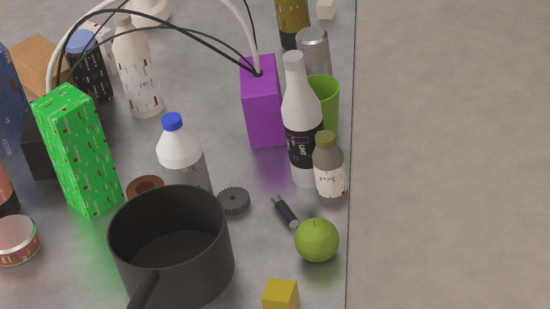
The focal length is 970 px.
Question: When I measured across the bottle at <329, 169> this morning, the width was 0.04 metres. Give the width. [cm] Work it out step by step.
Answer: Real size = 4.0 cm (your figure)
There's nothing to calculate: the width is 4.0 cm.
